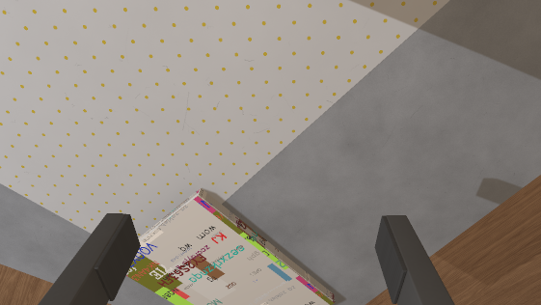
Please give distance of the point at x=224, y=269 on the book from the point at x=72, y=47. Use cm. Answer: 25.4 cm.
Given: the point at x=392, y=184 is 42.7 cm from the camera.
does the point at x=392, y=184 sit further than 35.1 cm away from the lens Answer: Yes.
